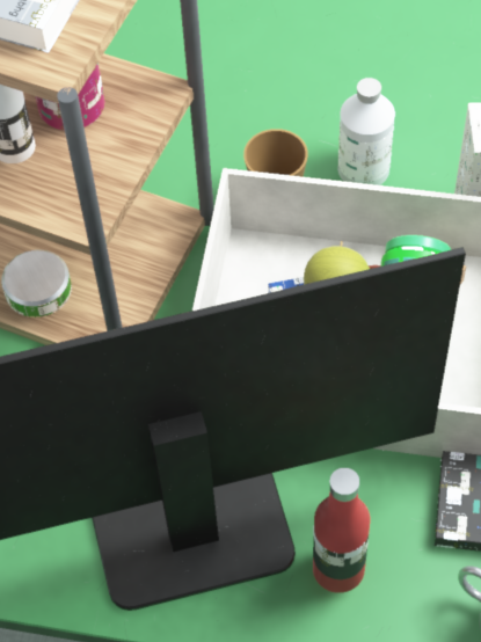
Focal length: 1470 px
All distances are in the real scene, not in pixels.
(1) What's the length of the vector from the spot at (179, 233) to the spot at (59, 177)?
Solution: 0.3 m or so.
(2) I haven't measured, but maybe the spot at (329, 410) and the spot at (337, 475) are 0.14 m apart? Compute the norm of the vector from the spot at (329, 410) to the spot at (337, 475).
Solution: That's roughly 0.09 m.
